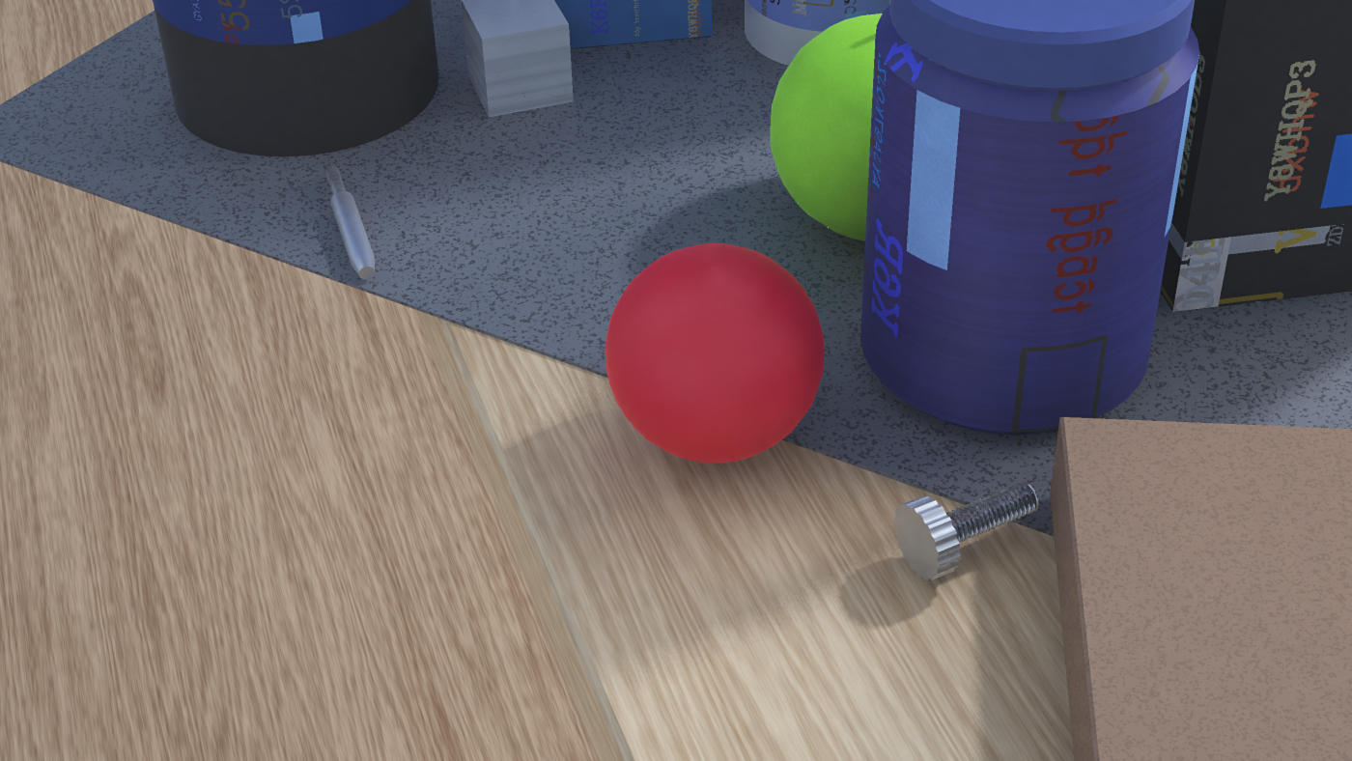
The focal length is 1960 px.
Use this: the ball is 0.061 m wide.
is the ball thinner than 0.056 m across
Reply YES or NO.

NO.

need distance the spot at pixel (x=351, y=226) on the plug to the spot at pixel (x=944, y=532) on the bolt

0.247 m.

